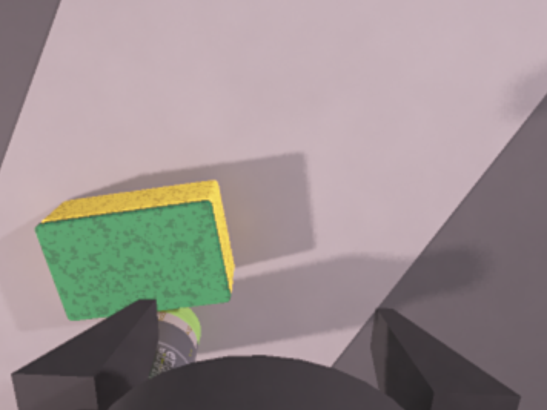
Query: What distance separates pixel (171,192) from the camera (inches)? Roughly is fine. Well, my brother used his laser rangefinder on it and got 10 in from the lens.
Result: The camera is 10 in from pixel (171,192).
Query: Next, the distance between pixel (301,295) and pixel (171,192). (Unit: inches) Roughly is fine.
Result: It comes to 5 in.
